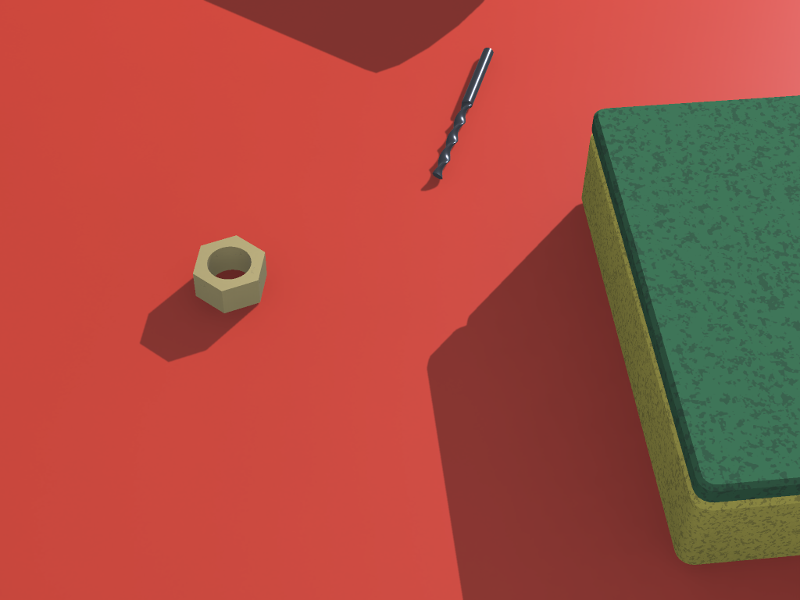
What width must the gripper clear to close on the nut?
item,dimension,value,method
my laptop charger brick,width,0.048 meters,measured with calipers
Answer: 0.018 meters
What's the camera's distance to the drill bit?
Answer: 0.416 meters
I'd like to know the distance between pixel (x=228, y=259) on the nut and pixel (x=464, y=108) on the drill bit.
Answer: 0.083 meters
